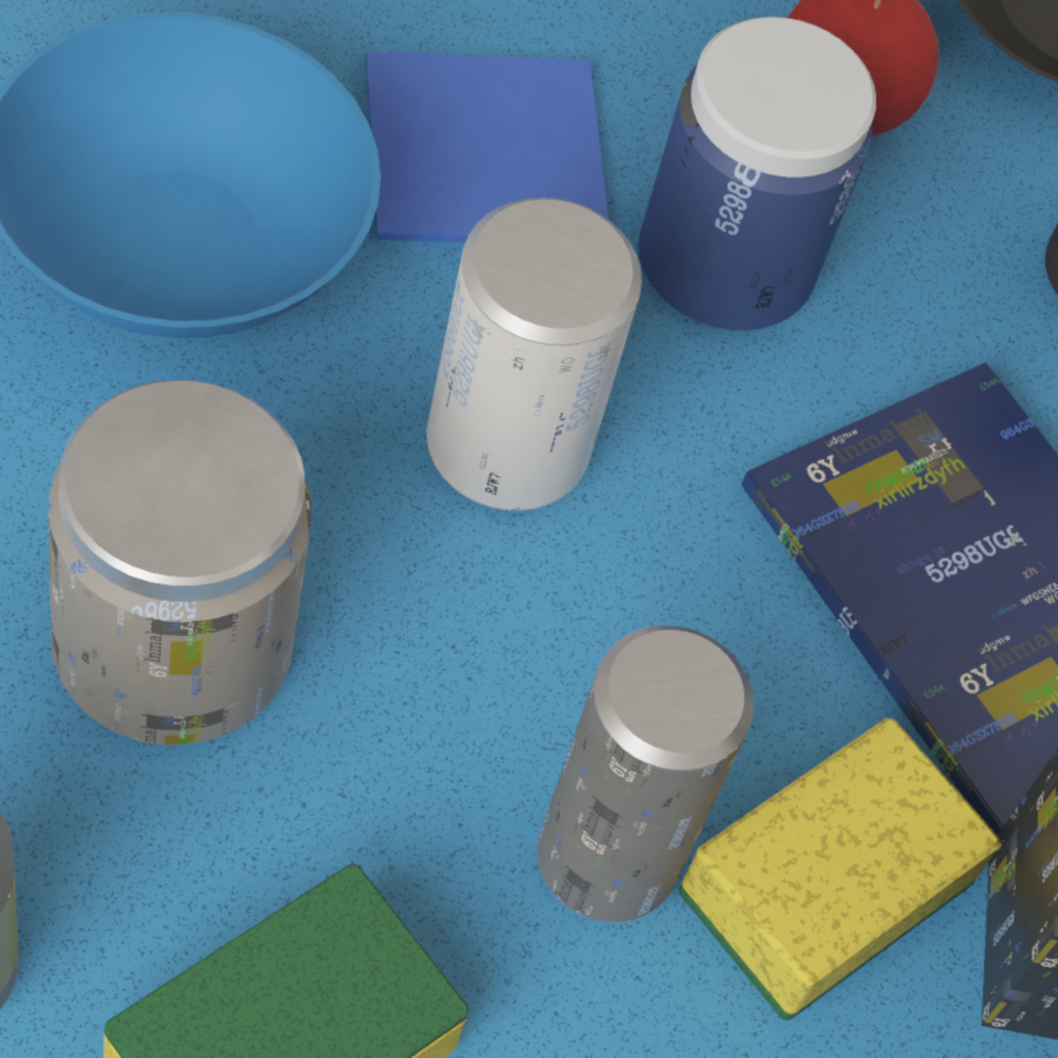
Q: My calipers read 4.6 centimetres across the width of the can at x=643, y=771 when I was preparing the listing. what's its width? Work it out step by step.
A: Real span = 4.6 cm, as given
No estimate is needed, so the answer is 4.6 cm.
